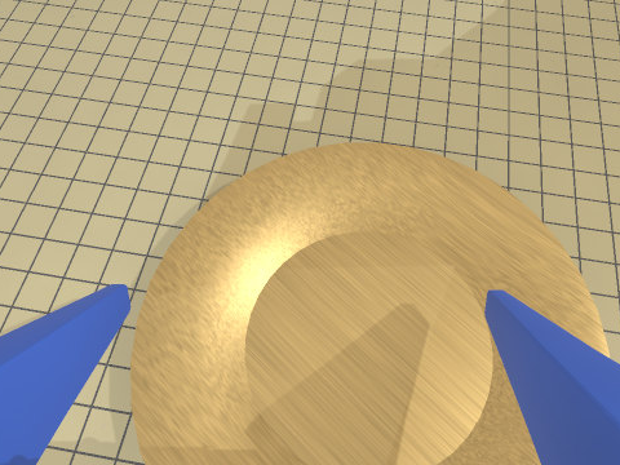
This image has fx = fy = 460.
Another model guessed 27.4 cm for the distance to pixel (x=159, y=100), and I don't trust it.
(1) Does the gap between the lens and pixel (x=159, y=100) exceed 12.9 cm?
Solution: yes
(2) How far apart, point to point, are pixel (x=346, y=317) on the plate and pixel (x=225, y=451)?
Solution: I get 5.3 cm.
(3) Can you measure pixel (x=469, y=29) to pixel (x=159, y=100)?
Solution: Roughly 14.4 cm.
